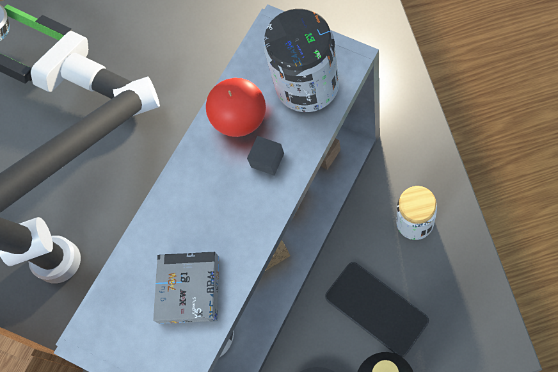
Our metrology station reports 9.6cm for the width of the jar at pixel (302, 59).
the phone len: 18.7cm
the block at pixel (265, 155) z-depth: 110.8cm
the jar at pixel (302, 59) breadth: 9.6cm
